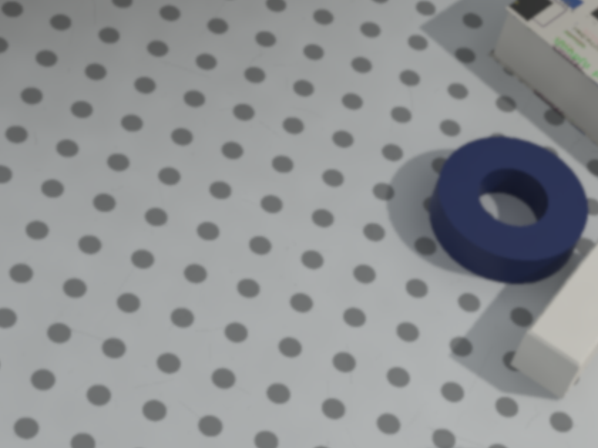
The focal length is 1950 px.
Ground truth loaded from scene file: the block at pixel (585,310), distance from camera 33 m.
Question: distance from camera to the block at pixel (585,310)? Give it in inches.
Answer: Roughly 32.8 inches. The 33 m figure must have the wrong number or unit.

